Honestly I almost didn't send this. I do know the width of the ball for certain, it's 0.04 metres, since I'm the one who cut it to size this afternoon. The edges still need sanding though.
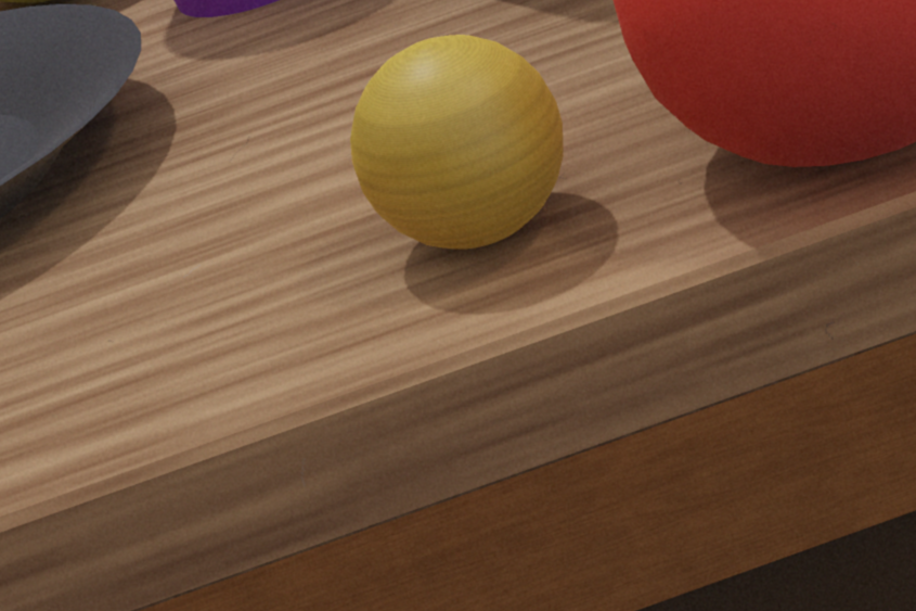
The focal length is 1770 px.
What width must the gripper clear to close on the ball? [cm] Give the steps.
Physical size ~ 4.0 cm (your figure)
Answer: 4.0 cm
